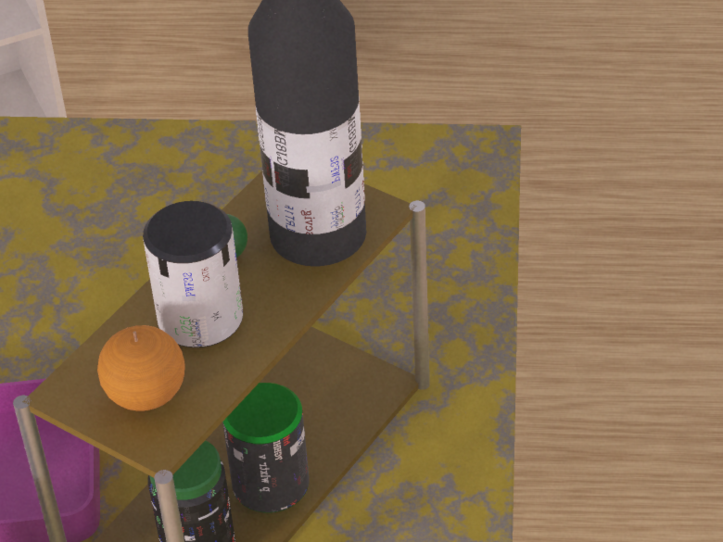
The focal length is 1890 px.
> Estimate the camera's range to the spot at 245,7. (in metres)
~3.43 m.
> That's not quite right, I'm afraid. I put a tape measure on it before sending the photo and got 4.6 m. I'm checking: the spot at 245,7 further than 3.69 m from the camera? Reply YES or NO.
YES.
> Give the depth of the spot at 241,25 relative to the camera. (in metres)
~4.55 m.
